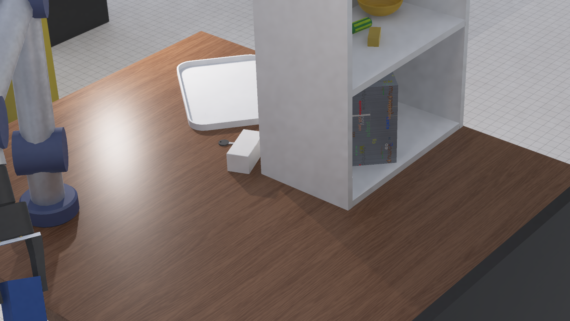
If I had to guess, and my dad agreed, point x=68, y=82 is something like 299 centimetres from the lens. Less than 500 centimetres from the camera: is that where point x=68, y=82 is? yes
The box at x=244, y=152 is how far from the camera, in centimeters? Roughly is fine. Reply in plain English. The box at x=244, y=152 sits about 217 centimetres away.
